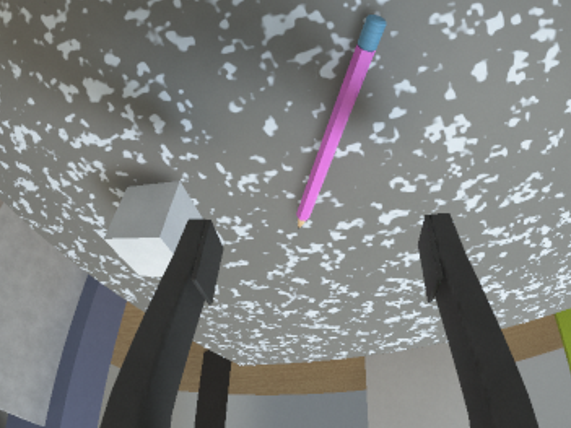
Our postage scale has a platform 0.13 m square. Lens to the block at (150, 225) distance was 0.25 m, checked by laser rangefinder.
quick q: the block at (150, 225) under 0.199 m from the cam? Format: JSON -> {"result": false}
